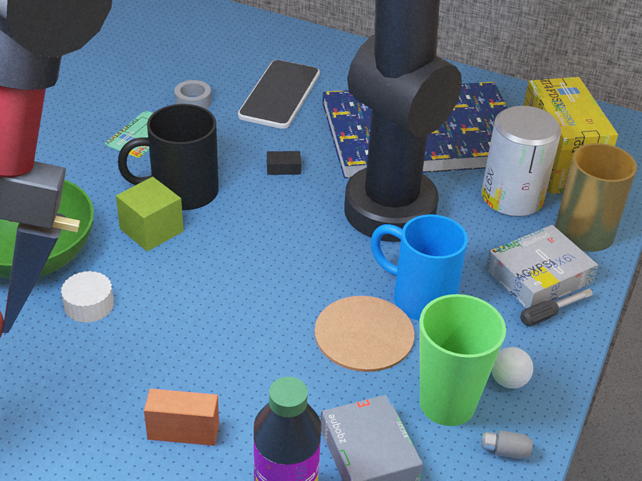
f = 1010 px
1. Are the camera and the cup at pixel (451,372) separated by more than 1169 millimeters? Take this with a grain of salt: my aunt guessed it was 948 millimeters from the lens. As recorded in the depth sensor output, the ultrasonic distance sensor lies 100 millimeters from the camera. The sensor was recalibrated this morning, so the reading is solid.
no
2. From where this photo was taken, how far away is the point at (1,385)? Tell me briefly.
Depth: 958 millimeters.
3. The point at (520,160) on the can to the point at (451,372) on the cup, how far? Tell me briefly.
About 328 millimeters.
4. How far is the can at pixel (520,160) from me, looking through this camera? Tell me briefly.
1114 millimeters.
